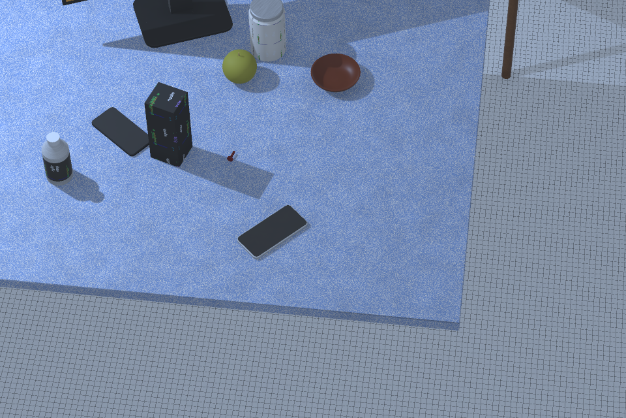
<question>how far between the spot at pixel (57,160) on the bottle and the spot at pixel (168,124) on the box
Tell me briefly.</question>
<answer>They're about 1 foot apart.</answer>
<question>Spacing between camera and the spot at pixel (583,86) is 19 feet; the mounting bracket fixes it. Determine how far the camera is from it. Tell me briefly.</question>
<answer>19 feet, as you mentioned.</answer>
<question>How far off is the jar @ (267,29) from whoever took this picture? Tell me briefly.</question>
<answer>Depth: 15 feet.</answer>
